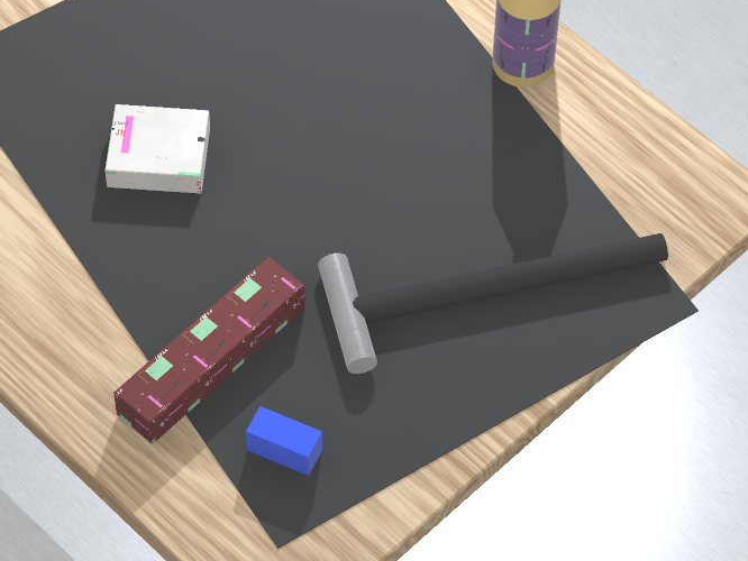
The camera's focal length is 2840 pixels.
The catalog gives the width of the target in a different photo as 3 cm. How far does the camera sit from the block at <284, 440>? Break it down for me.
True size ≈ 4.0 cm
Opposite edges: (275, 462), (292, 420)
Size in the image = √((292 − 275)² + (462 − 420)²) = 45 px
Depth = focal length × true size / size in the image = 2840 × 4.0 / 45 = 252.4 cm
